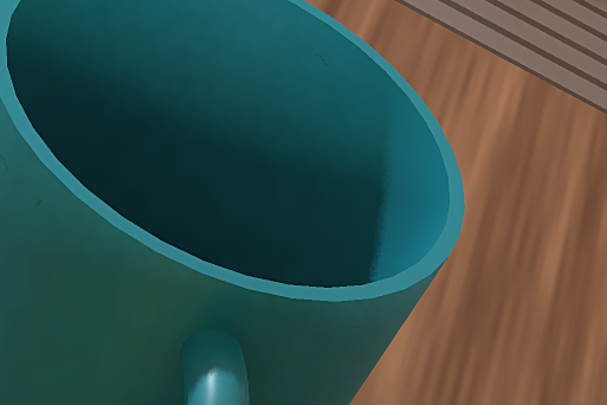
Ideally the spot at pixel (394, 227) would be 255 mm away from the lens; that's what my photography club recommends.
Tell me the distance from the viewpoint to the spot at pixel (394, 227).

About 347 mm.

